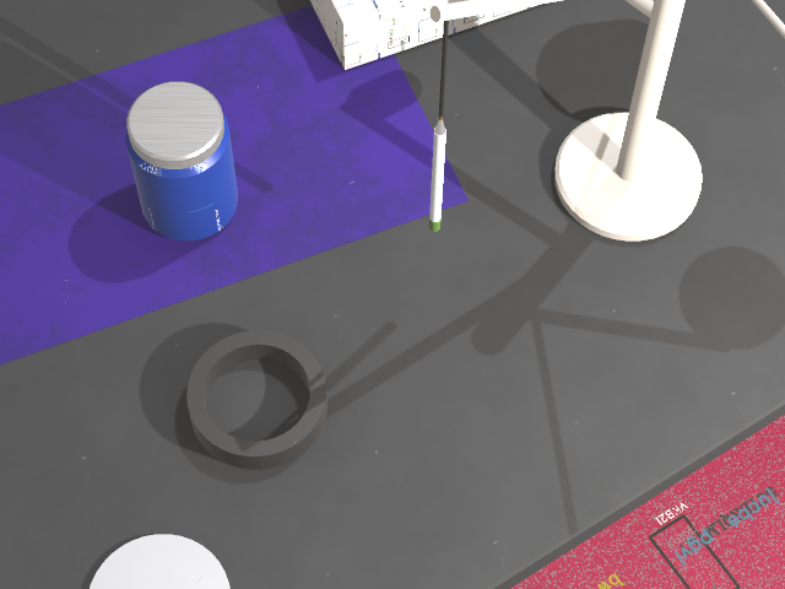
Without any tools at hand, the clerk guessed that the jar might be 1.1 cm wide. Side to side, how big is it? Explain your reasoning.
Depth ≈ 121.5 cm
Edges: (133, 169), (231, 152)
Span in pixels = √((231 - 133)² + (169 - 152)²) = 99 px
Focal length ≈ 1690 px
True span = depth · span in pixels / focal length = 121.5 · 99 / 1690 = 7.1 cm
